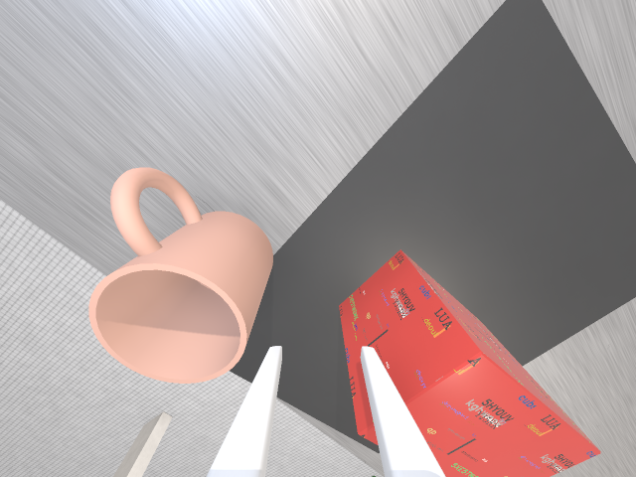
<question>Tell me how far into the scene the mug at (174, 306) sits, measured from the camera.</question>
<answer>roughly 15.7 cm</answer>
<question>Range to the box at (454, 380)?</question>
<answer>roughly 9.9 cm</answer>
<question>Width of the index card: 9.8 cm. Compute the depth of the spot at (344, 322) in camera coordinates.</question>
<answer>roughly 17.9 cm</answer>
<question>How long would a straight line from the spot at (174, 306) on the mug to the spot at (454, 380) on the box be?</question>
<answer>roughly 16.2 cm</answer>
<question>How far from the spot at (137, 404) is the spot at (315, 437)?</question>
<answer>roughly 106.5 cm</answer>
